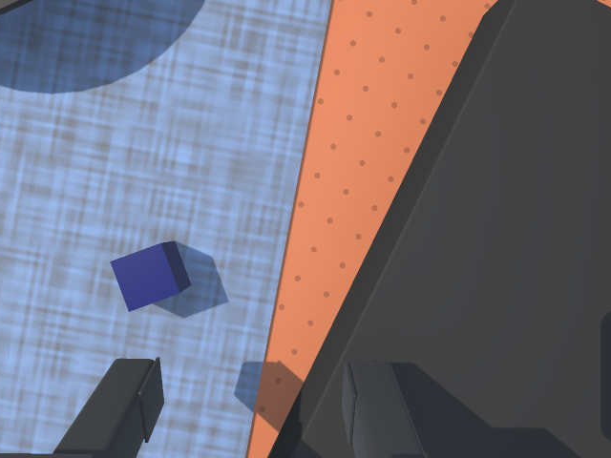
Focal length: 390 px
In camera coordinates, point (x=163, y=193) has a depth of 15.7 cm.
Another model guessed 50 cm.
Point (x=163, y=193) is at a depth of 15.7 cm.
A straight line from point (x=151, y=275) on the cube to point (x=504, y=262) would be 12.2 cm long.
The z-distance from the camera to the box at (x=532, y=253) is 13.6 cm.
